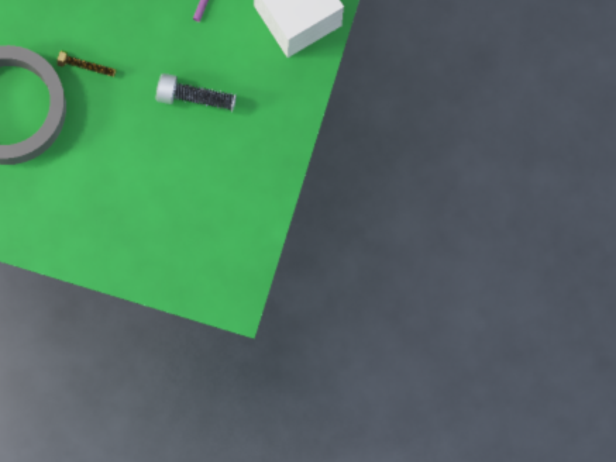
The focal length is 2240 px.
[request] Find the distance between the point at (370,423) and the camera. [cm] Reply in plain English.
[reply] It's 248 cm away.
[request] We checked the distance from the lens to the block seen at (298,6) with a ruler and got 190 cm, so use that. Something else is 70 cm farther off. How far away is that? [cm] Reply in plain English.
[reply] Going by the figure you gave, it's 260 cm.
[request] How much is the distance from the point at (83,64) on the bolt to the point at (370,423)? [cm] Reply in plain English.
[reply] It comes to 75 cm.
